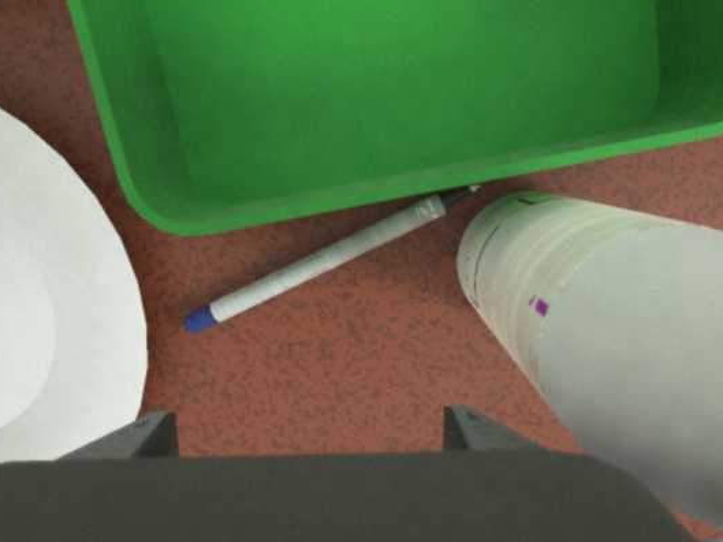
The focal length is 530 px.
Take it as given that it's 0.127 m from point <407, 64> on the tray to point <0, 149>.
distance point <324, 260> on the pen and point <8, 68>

0.117 m

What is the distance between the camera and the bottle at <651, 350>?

0.076 m

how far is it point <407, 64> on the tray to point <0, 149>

0.127 m

